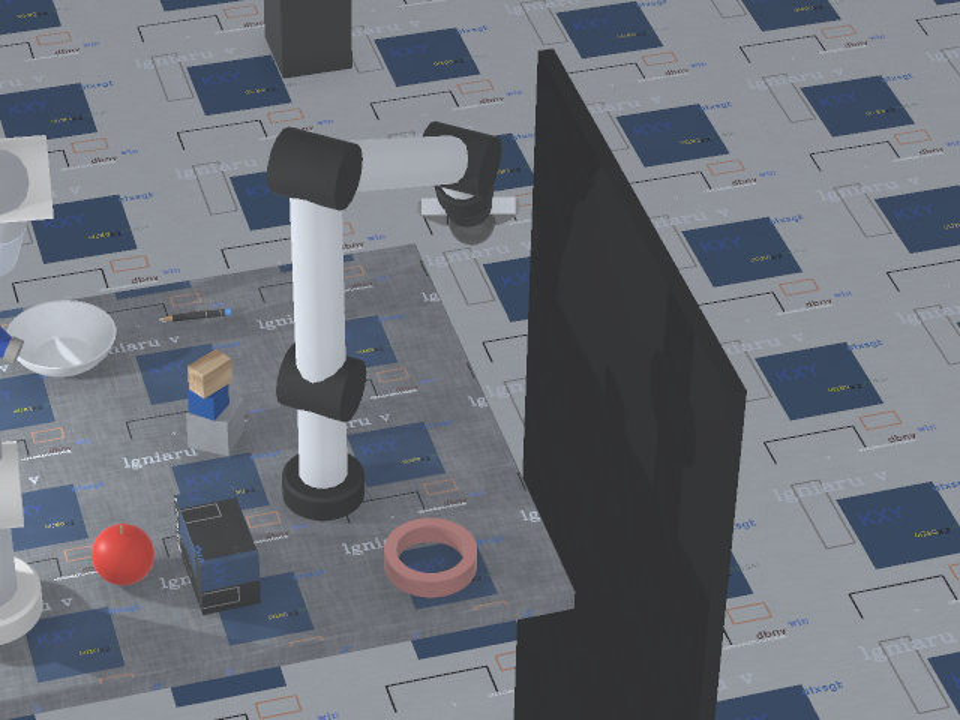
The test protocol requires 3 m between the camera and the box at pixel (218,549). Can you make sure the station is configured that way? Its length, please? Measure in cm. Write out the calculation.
Distance from the camera: about 325.2 cm
Endpoints: (198, 491), (236, 606)
Apparent span = sqrt((236 - 198)^2 + (606 - 491)^2) = 121 px
Focal length: about 2980 px
Physical span = distance from the camera * apparent span / focal length = 325.2 * 121 / 2980 = 13.2 cm
